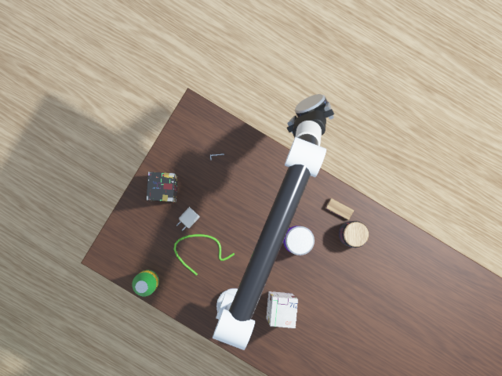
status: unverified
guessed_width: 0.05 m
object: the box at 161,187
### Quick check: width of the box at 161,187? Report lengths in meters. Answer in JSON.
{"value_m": 0.07}

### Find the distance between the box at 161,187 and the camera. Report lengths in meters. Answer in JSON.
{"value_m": 2.65}

